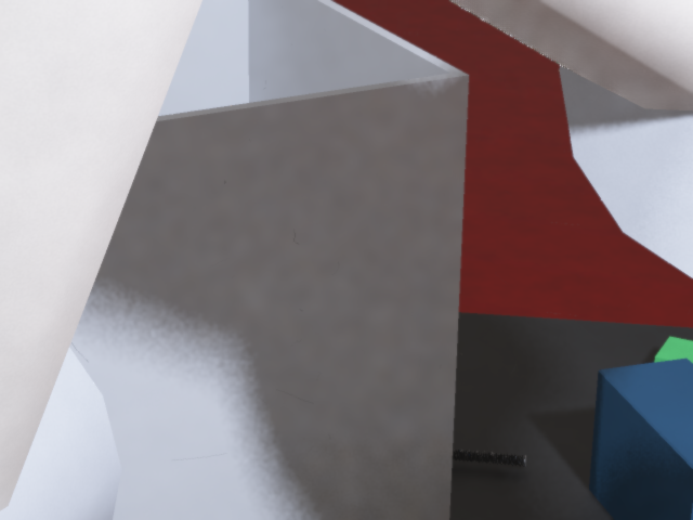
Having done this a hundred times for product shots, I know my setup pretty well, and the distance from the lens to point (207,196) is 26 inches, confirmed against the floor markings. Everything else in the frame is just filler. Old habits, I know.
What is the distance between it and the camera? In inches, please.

26 inches

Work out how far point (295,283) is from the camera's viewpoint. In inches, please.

27.3 inches

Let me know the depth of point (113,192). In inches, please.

16.8 inches

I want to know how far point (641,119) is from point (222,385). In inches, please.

10.6 inches

